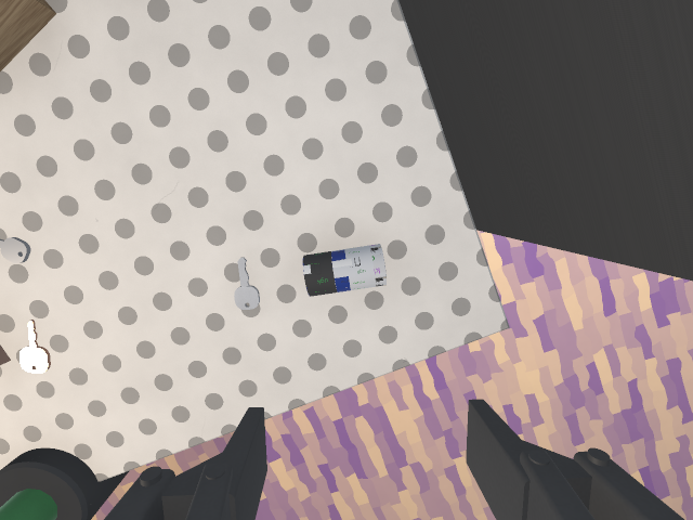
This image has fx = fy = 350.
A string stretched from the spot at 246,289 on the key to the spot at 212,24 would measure 20.3 cm.
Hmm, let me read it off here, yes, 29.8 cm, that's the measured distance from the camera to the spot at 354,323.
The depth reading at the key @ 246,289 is 28.9 cm.
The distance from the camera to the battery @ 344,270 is 25.6 cm.
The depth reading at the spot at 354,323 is 29.8 cm.
